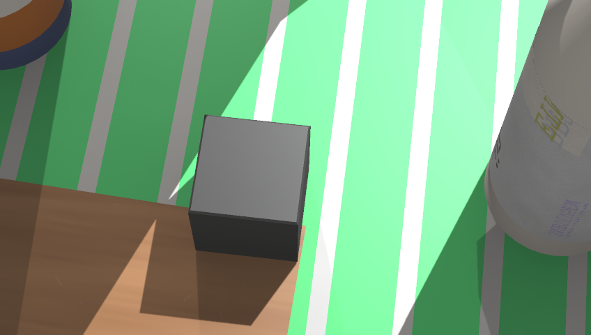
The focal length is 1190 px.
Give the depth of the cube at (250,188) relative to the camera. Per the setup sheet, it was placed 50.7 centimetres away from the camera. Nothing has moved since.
50.7 centimetres
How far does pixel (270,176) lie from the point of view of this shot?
50.9 centimetres
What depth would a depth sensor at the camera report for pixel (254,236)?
51.9 centimetres
